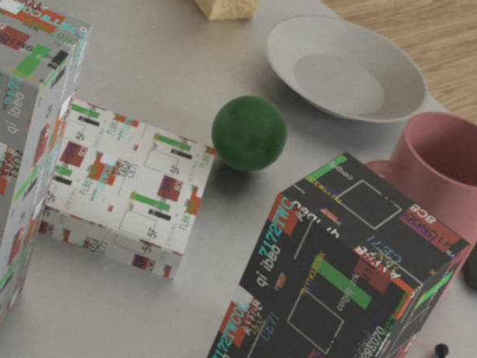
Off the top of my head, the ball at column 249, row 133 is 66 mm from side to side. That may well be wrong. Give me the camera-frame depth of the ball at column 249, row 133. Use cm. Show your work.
Actual size ~ 5.5 cm
Edges: (211, 133), (286, 133)
Apparent size = 286 - 211 = 75 px
Focal length ~ 1170 px
Distance = focal length * actual size / apparent size = 1170 * 5.5 / 75 = 85.8 cm
